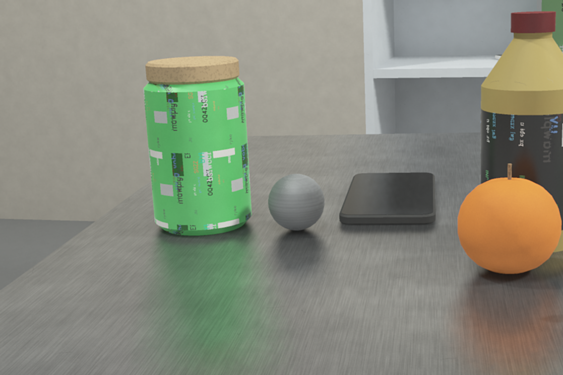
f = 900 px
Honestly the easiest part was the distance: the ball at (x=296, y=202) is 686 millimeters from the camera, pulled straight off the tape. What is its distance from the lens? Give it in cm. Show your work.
Distance = 68.6 cm (from the question)
There's nothing to calculate: the depth is 68.6 cm.
